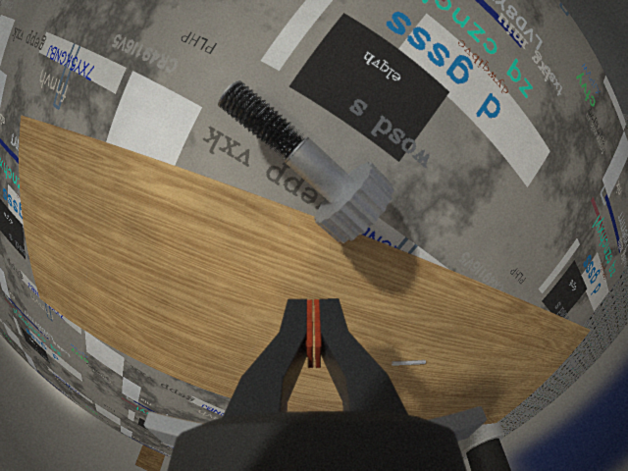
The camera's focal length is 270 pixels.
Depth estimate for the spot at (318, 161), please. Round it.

11cm.

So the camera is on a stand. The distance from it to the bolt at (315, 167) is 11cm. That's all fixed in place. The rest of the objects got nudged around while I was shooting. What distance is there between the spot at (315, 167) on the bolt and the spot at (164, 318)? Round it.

17cm.

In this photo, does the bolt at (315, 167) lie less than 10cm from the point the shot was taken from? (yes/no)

No.

